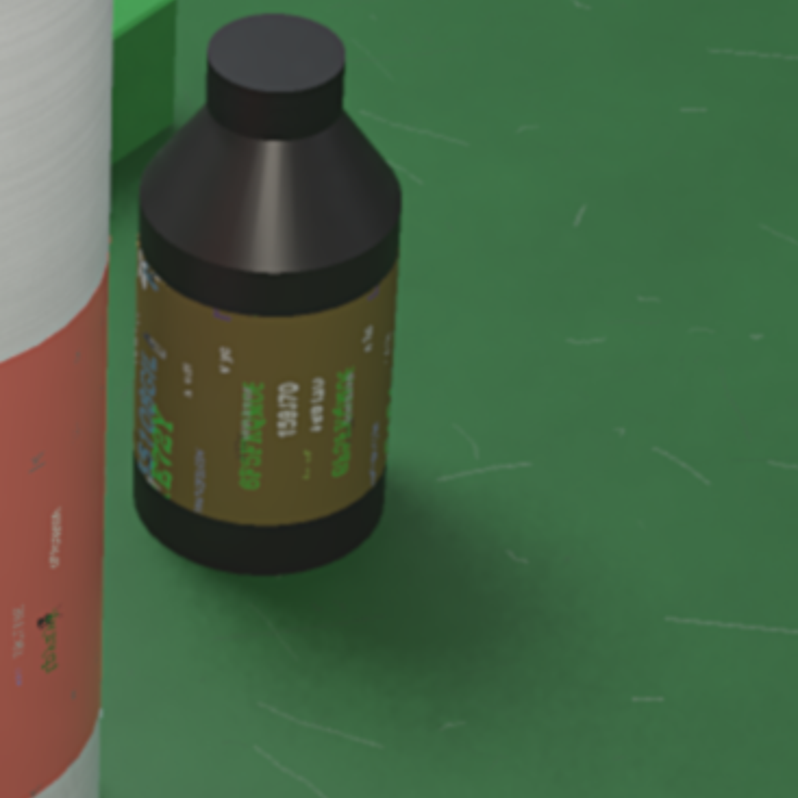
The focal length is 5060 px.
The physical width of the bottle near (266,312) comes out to 6 cm.
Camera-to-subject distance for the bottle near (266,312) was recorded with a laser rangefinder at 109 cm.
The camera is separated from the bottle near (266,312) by 109 cm.
